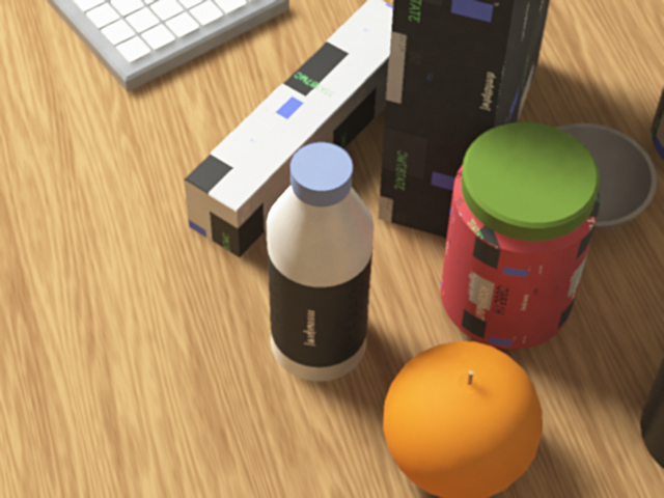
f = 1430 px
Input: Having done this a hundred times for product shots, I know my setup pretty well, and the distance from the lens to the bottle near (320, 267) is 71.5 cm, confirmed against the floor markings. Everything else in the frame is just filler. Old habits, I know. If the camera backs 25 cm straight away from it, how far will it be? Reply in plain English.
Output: Going by the figure you gave, it's 96.5 cm.
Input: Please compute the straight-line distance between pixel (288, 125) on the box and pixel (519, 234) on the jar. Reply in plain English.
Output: 18.5 cm
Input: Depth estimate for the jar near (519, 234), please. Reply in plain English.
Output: 73 cm from the camera.
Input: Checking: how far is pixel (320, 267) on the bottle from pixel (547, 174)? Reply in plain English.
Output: 13 cm
